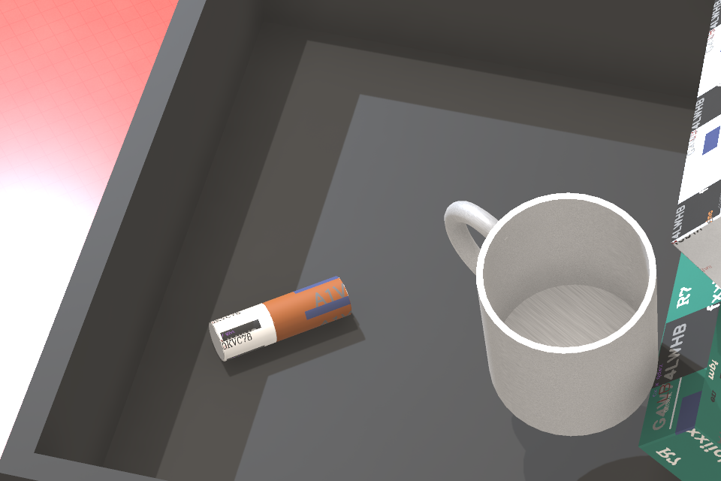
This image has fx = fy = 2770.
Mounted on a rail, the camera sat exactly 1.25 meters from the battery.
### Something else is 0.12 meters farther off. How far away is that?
It works out to 1.37 meters.

